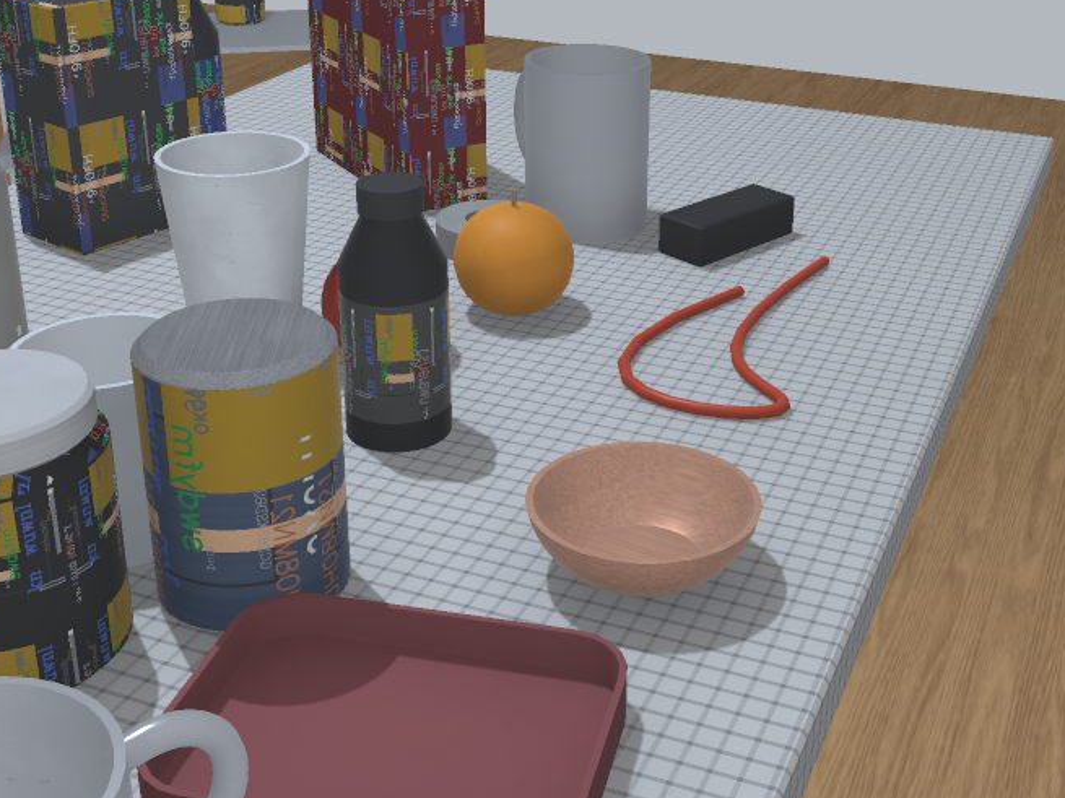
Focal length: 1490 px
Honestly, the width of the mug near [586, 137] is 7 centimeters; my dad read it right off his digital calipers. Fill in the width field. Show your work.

Actual size = 7.0 cm (from the question)
No estimate is needed, so the answer is 7.0 cm.
